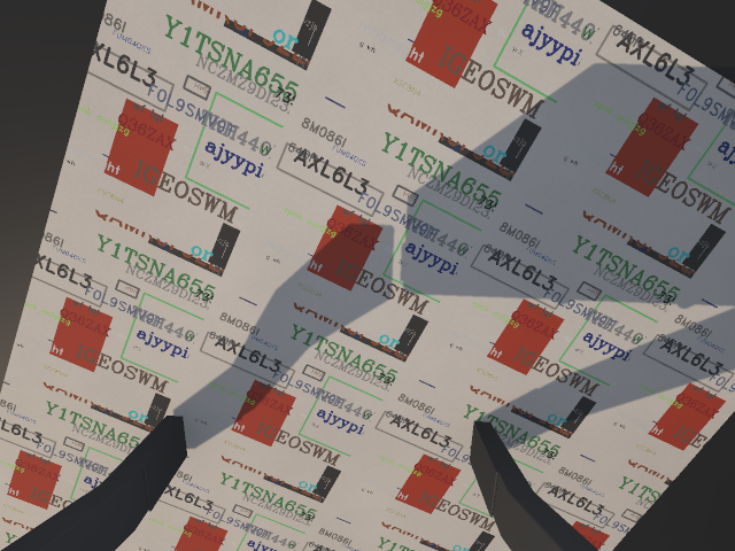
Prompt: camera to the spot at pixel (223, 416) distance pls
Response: 117 mm

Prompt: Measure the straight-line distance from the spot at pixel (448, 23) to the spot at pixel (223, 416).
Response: 129 mm

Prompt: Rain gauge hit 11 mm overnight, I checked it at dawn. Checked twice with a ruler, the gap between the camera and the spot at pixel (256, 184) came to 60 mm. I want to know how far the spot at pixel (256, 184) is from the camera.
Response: 60 mm

